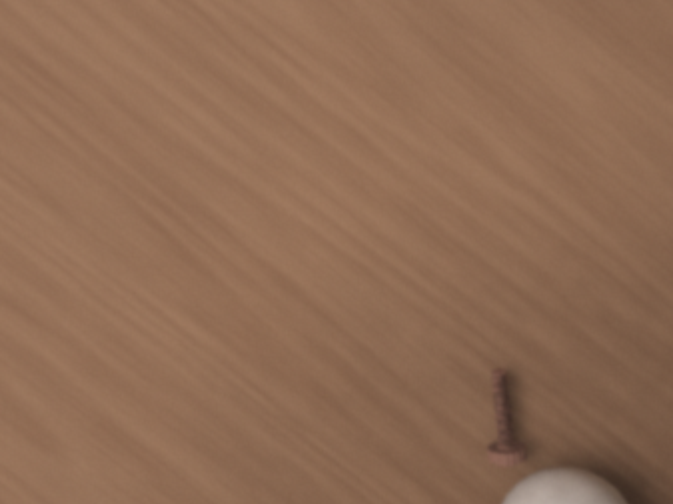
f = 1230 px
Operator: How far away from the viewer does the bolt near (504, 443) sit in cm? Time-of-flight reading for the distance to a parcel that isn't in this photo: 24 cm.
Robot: 31.2 cm.
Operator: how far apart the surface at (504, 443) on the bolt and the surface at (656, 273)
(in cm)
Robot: 5.6 cm.
